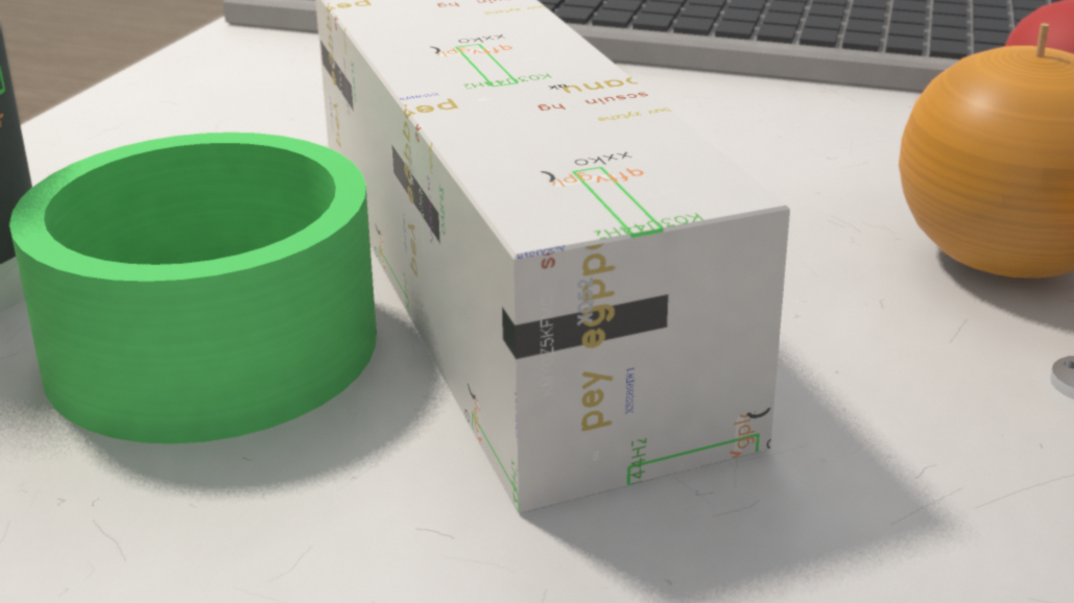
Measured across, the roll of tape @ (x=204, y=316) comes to 8.8 cm.
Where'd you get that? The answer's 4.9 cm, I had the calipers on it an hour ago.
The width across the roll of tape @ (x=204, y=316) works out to 4.9 cm.
